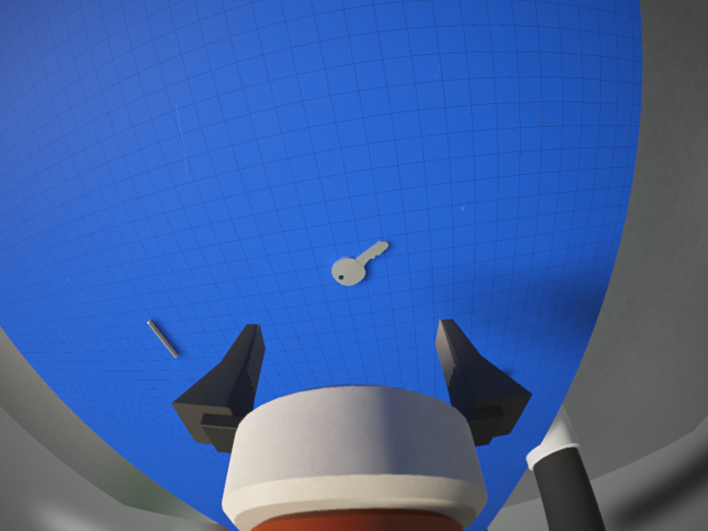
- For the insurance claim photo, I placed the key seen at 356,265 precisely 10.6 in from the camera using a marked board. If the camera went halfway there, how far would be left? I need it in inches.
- Going by the figure you gave, it's 5.3 in.
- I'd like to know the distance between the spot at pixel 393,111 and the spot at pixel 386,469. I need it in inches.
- I get 7.8 in.
